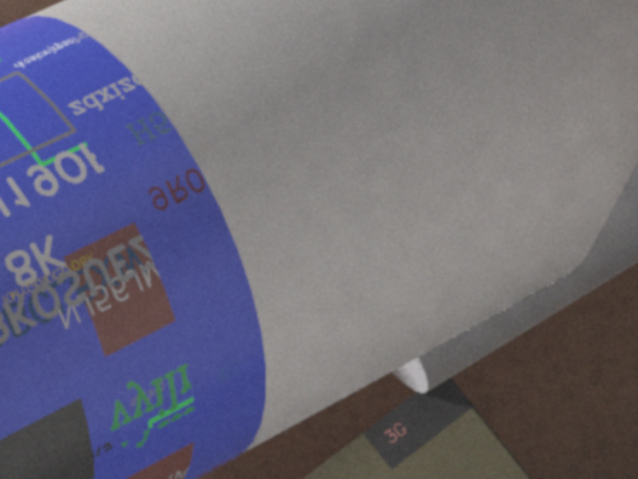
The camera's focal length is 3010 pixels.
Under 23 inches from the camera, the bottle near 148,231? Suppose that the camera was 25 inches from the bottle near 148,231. No
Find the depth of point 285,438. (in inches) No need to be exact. 36 inches
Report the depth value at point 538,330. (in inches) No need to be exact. 36 inches
